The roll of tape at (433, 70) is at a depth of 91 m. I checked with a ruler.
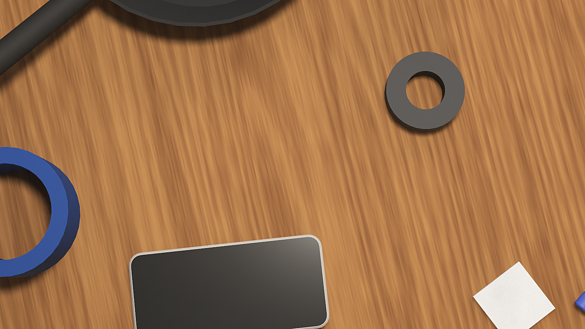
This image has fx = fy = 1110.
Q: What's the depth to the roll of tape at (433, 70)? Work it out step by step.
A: 91 m can't be right, so I'll go by the picture.
True size ≈ 6.4 cm
Edges: (393, 67), (454, 116)
Size in pixels = √((454 − 393)² + (116 − 67)²) = 78 px
Distance from the camera = focal length × true size ÷ size in pixels = 1110 × 6.4 ÷ 78 = 91.1 cm
